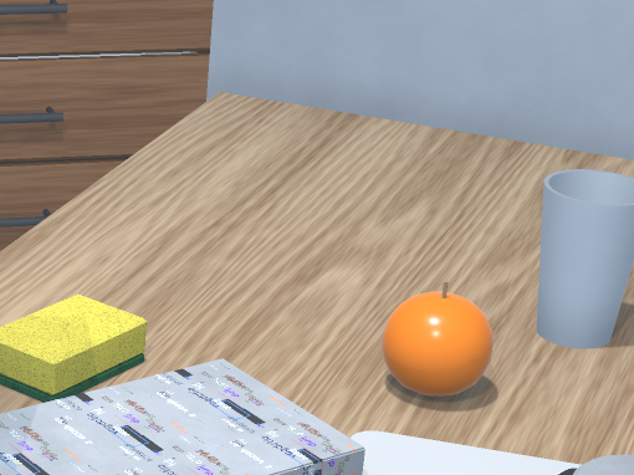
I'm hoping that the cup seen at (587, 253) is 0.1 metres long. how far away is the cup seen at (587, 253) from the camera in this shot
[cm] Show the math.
Real size ≈ 11.4 cm
Edge pixels: (590, 347), (599, 170)
Size in the image = √((599 − 590)² + (347 − 170)²) = 177 px
Focal length ≈ 1910 px
Distance = focal length × real size / size in the image = 1910 × 11.4 / 177 = 123.0 cm
